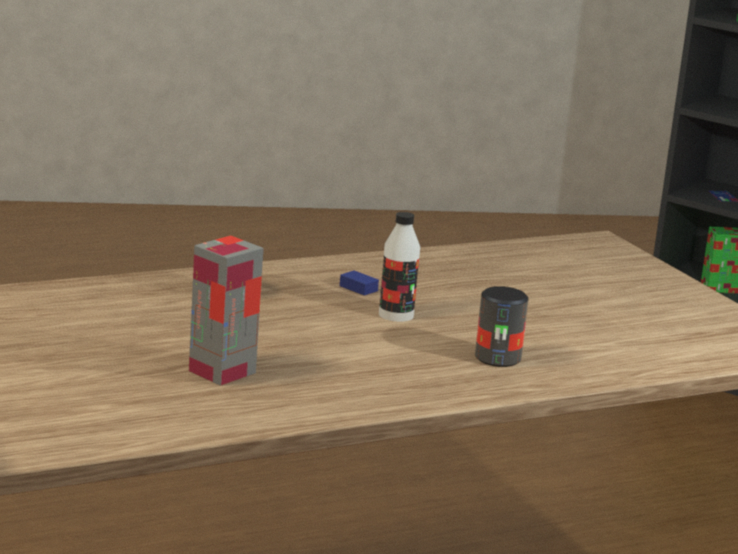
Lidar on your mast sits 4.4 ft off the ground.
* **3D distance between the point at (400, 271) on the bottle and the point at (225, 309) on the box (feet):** 1.3
